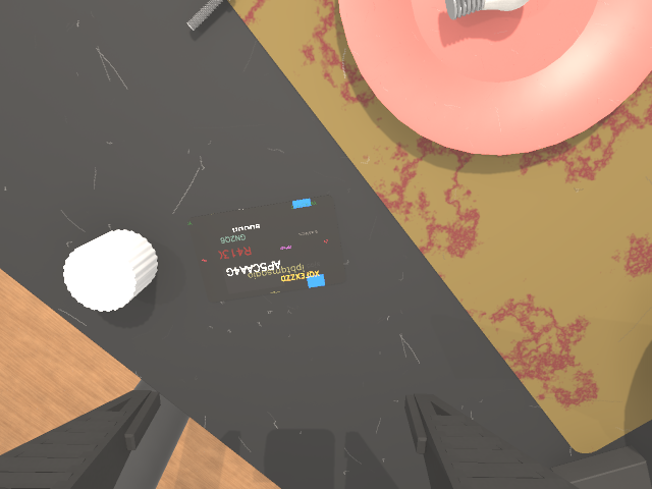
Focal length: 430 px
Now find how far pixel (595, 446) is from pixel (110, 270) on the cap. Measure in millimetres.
328
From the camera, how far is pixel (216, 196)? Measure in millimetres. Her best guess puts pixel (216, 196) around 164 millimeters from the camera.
244
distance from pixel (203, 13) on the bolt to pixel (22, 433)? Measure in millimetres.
1569
